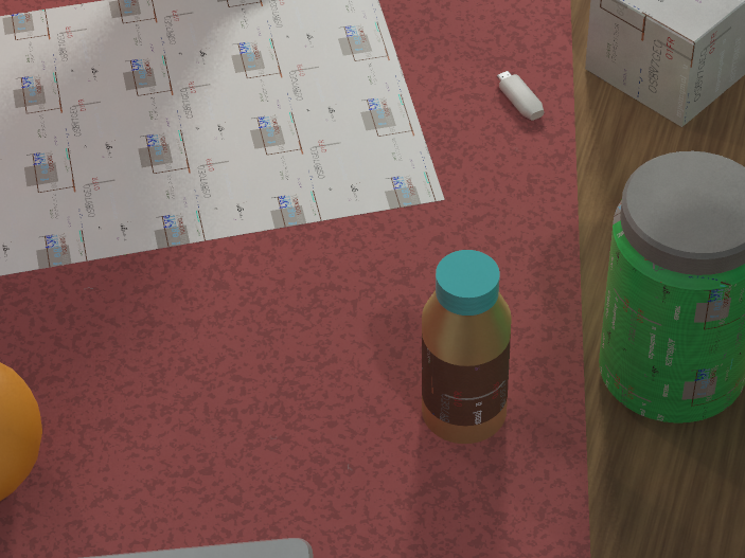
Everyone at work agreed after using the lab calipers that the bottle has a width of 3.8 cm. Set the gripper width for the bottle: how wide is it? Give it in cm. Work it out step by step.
Physical span = 3.8 cm (given)
Answer: 3.8 cm
